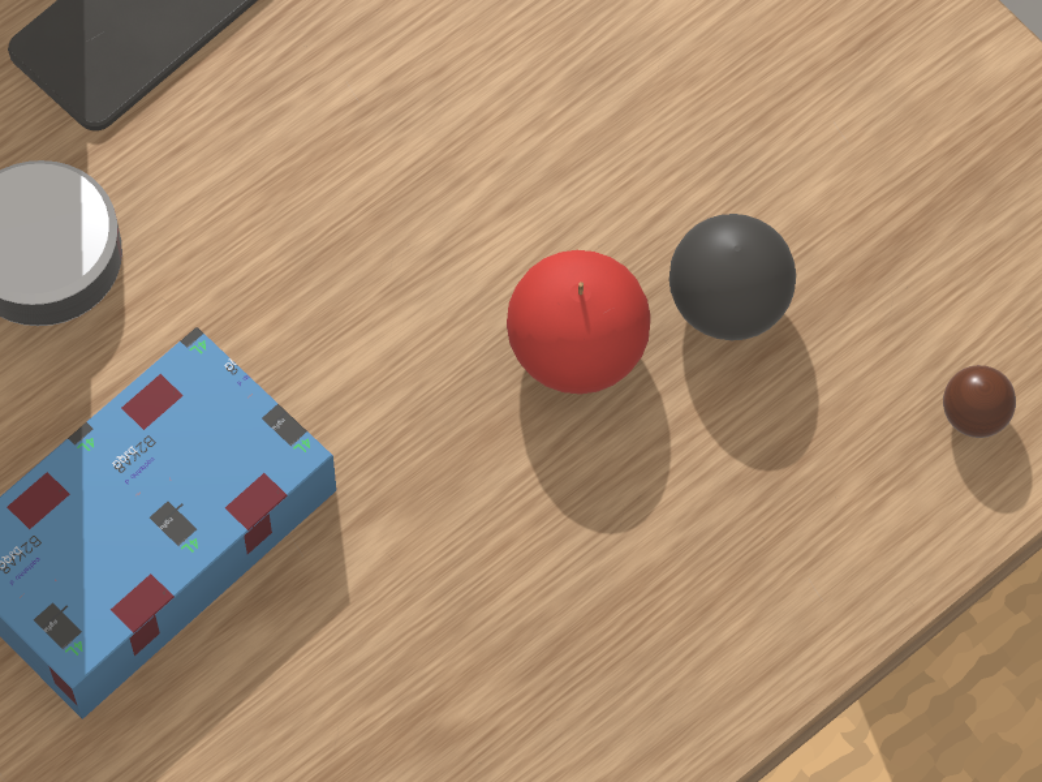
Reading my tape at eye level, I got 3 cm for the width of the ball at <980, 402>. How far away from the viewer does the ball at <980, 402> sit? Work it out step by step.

Actual size: about 3.0 cm (from the question)
Endpoints: (943, 401), (1015, 401)
Apparent size = 1015 - 943 = 72 px
Focal length: about 3300 px
Distance = focal length * actual size / apparent size = 3300 * 3.0 / 72 = 137.5 cm
